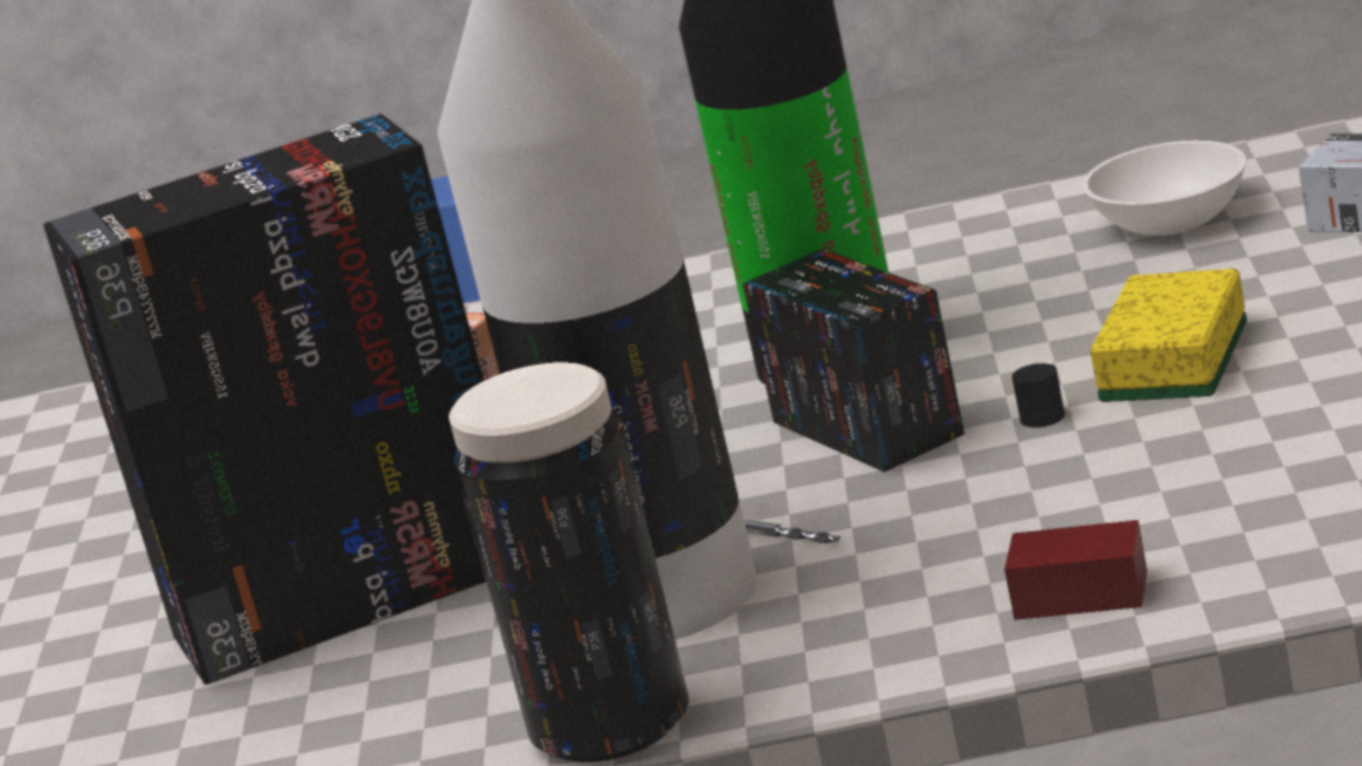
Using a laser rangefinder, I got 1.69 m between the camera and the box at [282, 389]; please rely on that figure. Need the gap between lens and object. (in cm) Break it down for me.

Distance ≈ 169.0 cm (from the question)
So the depth is 169.0 cm.
